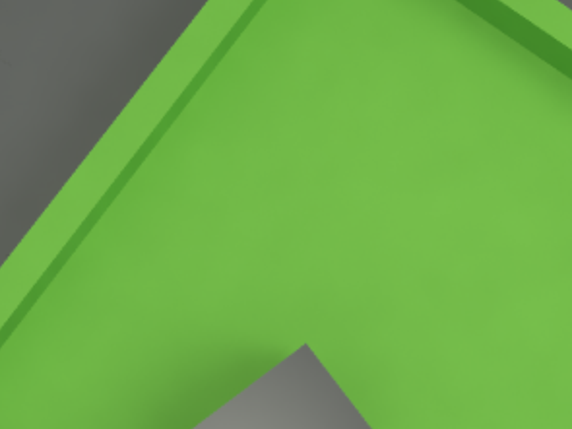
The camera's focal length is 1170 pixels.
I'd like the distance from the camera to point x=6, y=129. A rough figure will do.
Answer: around 24 centimetres
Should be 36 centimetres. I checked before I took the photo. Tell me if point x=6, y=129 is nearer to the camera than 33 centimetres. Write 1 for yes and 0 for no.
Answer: 0
